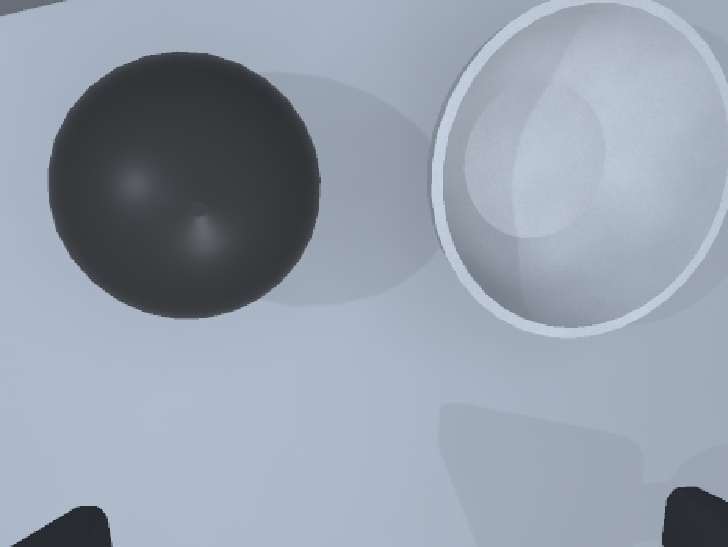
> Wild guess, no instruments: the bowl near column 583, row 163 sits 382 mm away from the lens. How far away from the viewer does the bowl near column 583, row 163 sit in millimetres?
231 mm
